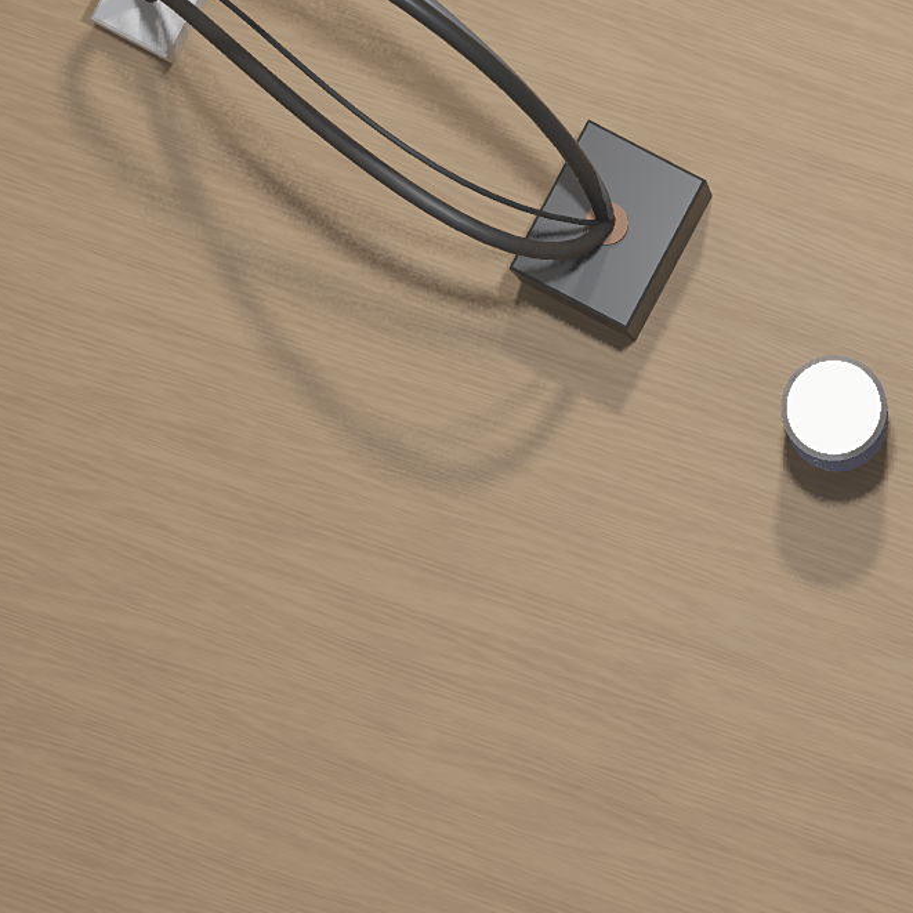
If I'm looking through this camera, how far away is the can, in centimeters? 264
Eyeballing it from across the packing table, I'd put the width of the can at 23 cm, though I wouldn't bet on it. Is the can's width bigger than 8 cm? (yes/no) no
